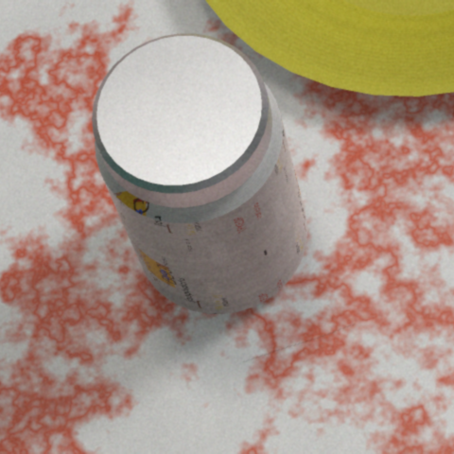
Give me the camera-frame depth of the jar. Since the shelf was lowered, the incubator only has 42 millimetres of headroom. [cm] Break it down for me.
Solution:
True size ≈ 6.1 cm
Opposite edges: (113, 203), (287, 144)
Size in pixels = √((287 − 113)² + (203 − 144)²) = 184 px
Focal length ≈ 2220 px
Distance from the camera = focal length × true size / size in pixels = 2220 × 6.1 / 184 = 73.6 cm
